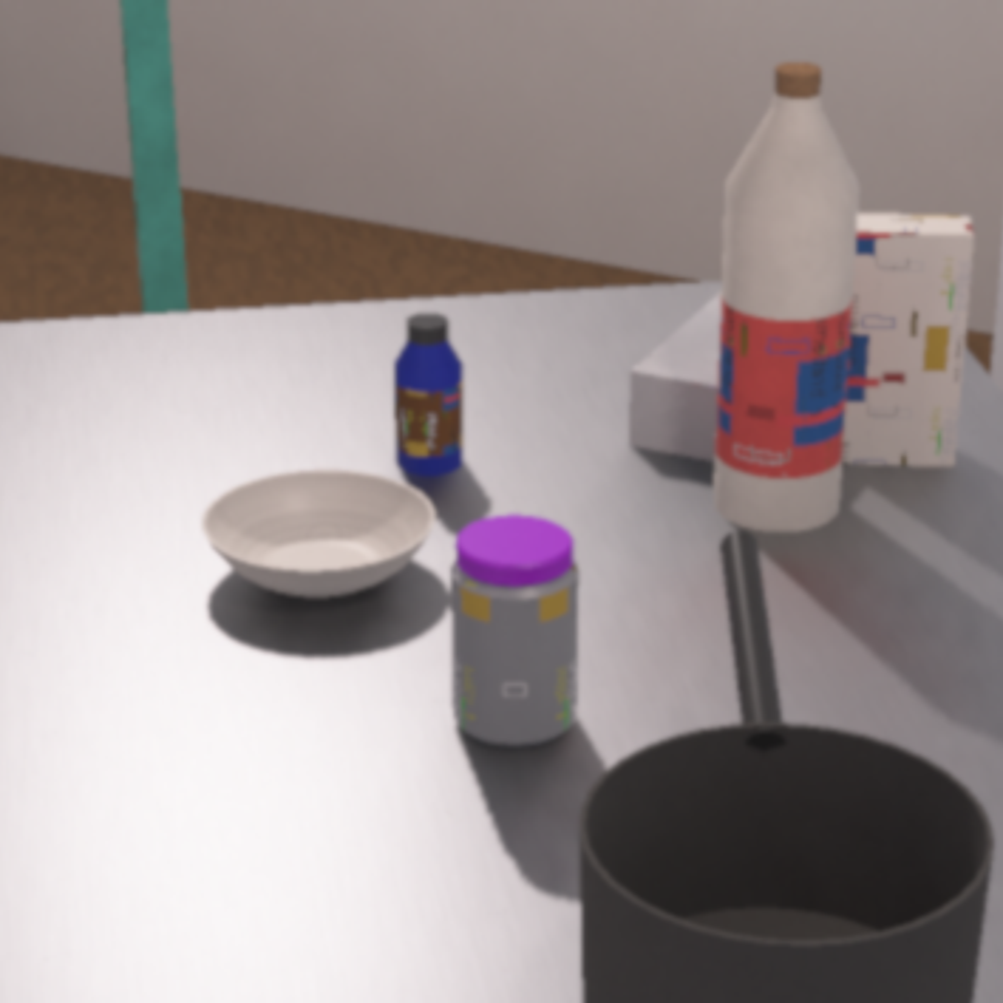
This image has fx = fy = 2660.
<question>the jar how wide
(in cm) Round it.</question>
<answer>7cm.</answer>
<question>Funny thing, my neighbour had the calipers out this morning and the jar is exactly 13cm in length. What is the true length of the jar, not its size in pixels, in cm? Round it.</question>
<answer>13cm.</answer>
